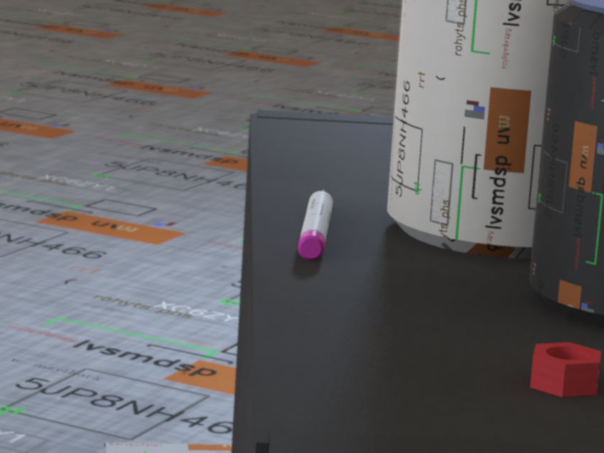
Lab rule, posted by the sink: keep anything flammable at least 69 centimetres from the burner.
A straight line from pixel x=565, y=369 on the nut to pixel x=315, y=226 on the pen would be 16.6 centimetres long.
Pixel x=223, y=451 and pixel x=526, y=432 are 60.6 centimetres apart.
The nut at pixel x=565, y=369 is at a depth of 57.4 centimetres.
